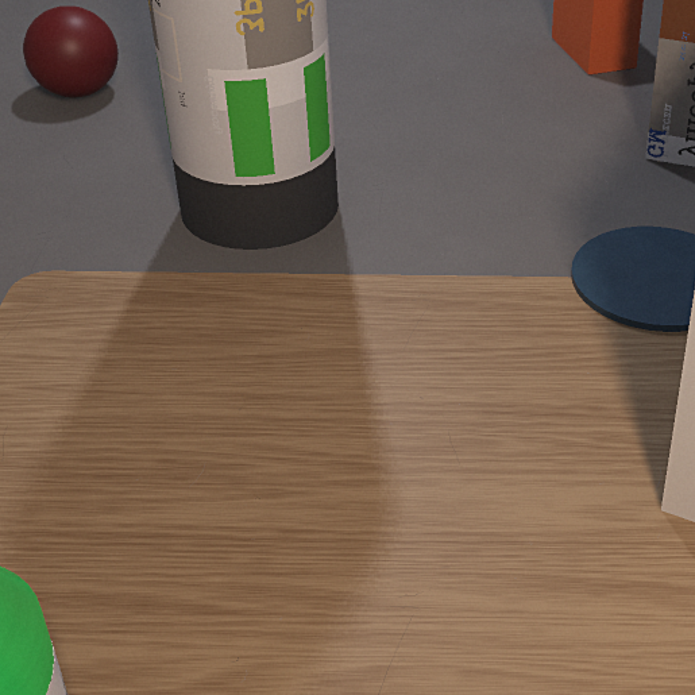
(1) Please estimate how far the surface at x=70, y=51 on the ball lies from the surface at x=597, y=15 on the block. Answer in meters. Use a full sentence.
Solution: From the surface at x=70, y=51 on the ball to the surface at x=597, y=15 on the block it is 0.34m.
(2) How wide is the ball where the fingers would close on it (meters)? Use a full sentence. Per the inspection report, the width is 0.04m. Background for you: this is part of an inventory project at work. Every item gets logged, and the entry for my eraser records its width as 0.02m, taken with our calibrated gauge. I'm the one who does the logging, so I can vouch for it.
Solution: The span of the ball from edge to edge is 0.04m.
